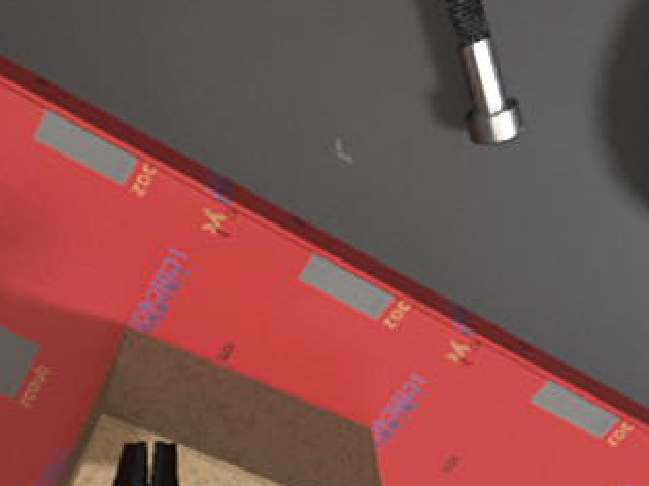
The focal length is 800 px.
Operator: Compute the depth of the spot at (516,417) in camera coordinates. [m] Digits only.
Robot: 0.17
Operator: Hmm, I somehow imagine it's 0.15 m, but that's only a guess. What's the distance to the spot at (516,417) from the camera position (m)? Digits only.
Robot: 0.17
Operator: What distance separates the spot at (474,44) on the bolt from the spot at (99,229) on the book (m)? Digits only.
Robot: 0.073
